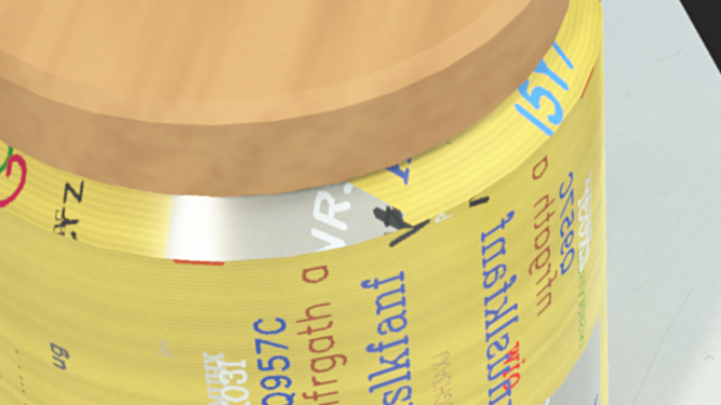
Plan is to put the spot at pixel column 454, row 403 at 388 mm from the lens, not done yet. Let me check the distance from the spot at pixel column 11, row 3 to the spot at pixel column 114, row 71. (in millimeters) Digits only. 19
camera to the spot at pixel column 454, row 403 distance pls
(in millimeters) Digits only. 445
